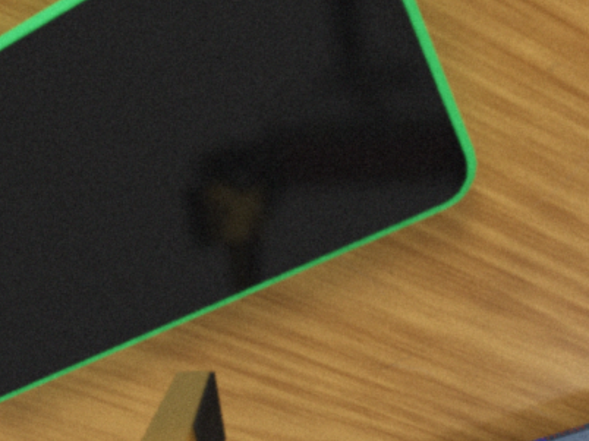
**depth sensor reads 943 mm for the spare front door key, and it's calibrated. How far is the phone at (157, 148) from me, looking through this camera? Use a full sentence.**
The distance between the lens and the phone at (157, 148) is 120 mm.

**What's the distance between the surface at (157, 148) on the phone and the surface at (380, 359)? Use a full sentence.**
Going straight from the surface at (157, 148) on the phone to the surface at (380, 359) covers 76 mm.

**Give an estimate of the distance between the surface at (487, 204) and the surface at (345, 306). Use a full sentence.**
The direct distance between the surface at (487, 204) and the surface at (345, 306) works out to 42 mm.

